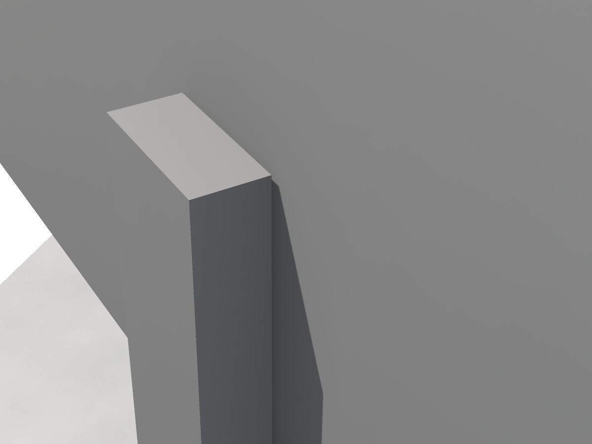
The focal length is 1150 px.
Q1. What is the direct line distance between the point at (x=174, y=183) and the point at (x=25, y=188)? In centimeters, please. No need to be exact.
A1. 28 centimeters

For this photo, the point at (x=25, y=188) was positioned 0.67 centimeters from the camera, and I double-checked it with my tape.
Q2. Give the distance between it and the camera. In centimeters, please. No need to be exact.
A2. 0.67 centimeters can't be right. It looks like about 57 centimeters.

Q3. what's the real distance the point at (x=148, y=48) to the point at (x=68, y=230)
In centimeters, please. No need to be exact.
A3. 17 centimeters

